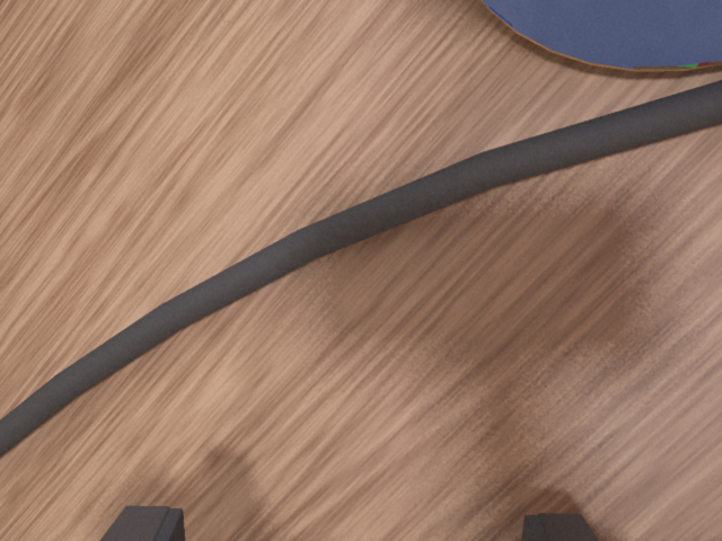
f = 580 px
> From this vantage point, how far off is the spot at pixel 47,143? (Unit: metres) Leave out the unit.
0.128
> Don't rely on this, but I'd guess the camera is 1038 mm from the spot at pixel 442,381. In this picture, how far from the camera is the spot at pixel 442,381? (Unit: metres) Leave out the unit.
0.096
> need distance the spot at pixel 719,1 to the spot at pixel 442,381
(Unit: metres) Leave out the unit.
0.064
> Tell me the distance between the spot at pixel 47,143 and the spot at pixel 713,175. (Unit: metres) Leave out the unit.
0.13
